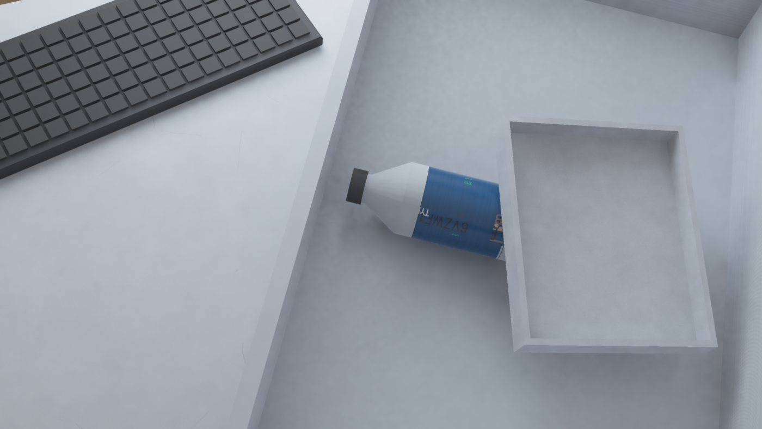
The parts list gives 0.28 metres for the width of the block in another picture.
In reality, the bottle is 0.062 metres wide.
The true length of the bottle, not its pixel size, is 0.134 metres.
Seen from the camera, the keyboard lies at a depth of 0.987 metres.
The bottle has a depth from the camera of 0.902 metres.
